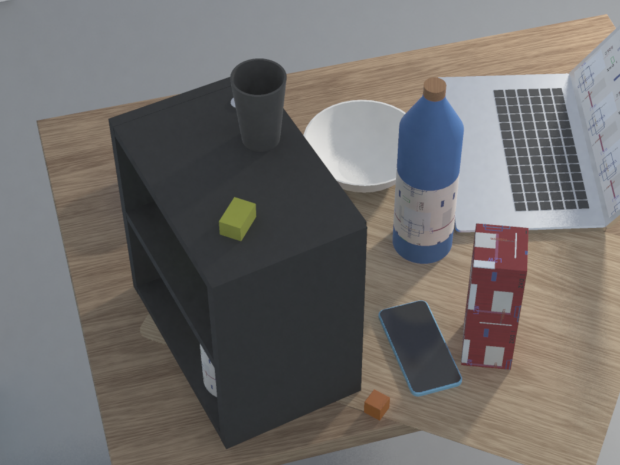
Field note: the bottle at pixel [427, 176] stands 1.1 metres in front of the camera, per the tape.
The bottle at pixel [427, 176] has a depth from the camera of 1.1 metres.
